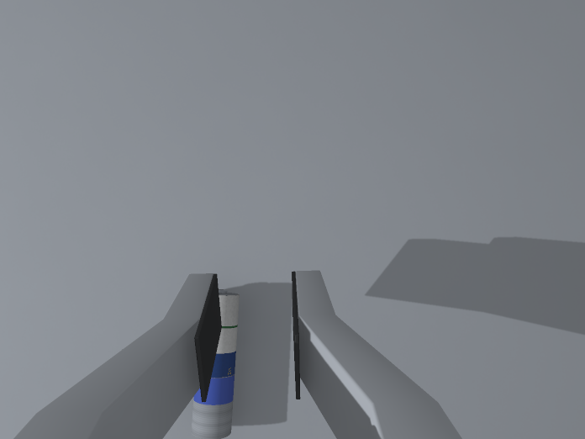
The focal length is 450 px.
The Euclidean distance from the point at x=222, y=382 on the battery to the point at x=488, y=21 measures 17.6 cm.
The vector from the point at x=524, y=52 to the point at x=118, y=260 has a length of 18.3 cm.
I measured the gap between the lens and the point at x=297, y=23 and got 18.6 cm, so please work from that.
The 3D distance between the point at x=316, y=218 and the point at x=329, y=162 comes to 2.3 cm.
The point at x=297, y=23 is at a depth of 18.6 cm.
